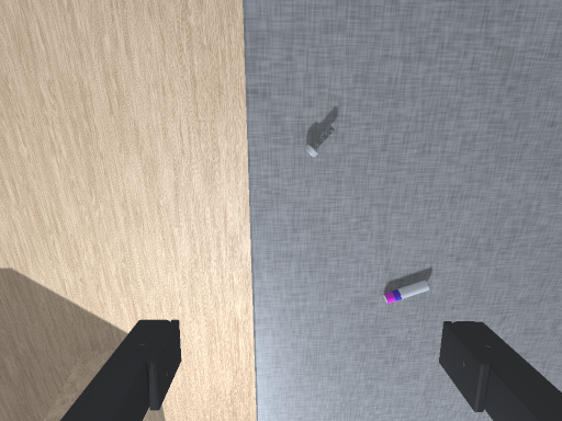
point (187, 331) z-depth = 135.3 cm
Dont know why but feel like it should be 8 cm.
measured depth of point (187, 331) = 135.3 cm
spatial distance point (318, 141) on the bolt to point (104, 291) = 124 cm
